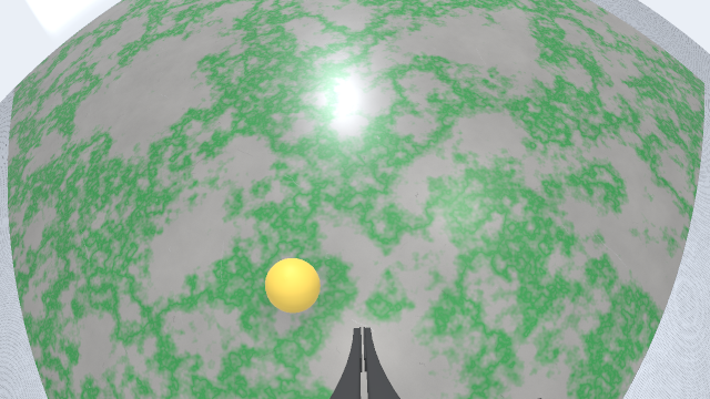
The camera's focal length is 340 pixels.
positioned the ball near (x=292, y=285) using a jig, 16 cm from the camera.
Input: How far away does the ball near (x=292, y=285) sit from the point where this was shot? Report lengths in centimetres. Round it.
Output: 16
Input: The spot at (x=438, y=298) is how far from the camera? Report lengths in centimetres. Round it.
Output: 18
